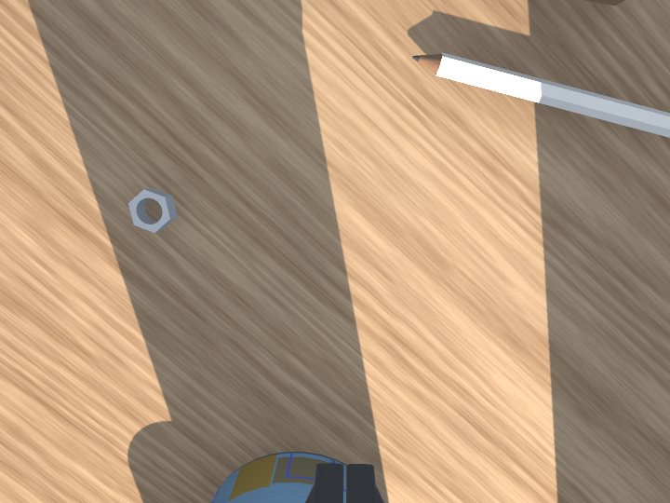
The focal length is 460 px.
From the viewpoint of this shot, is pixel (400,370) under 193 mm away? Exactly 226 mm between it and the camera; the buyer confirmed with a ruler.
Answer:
No.
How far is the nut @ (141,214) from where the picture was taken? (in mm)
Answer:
210
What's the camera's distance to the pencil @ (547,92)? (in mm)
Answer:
188
